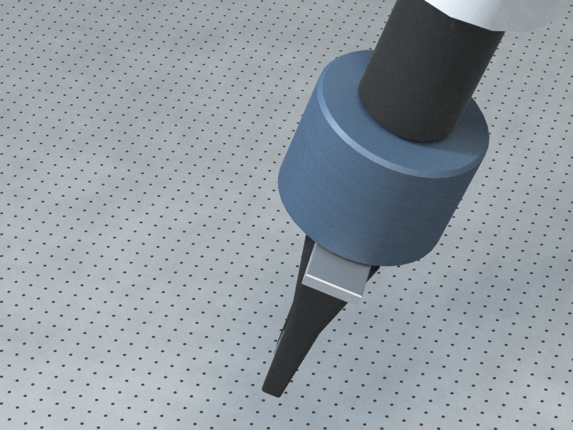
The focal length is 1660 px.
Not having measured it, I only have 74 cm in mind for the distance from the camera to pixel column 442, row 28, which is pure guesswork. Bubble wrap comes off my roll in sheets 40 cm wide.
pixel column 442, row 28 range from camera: 60 cm.
